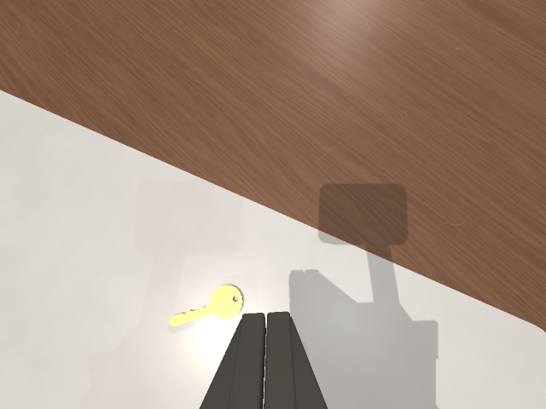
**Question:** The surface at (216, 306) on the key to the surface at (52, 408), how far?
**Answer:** Approx. 11.7 centimetres

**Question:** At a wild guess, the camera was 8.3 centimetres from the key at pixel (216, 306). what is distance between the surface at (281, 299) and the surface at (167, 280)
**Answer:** Approx. 8 centimetres

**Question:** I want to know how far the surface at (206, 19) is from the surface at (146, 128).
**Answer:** Approx. 12 centimetres

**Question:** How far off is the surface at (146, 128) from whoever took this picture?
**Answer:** Approx. 22.1 centimetres

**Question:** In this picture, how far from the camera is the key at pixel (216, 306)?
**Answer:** Approx. 17.9 centimetres

